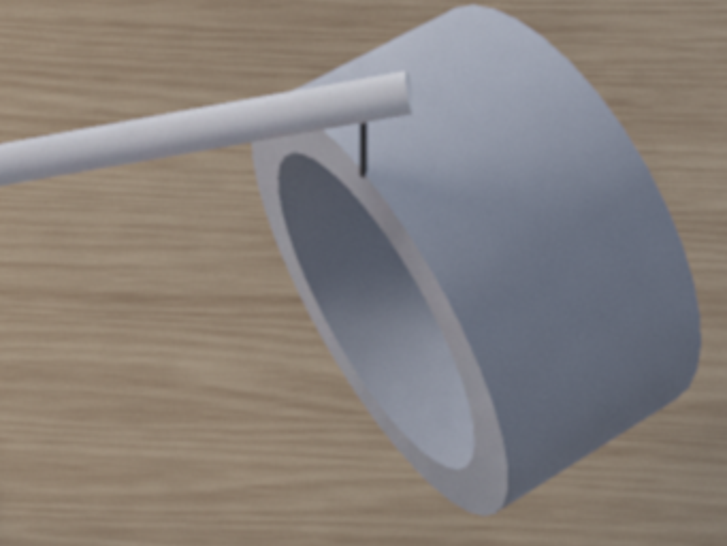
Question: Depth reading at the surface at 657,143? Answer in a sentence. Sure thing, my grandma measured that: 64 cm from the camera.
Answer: The range from the camera to the surface at 657,143 is 64 cm.

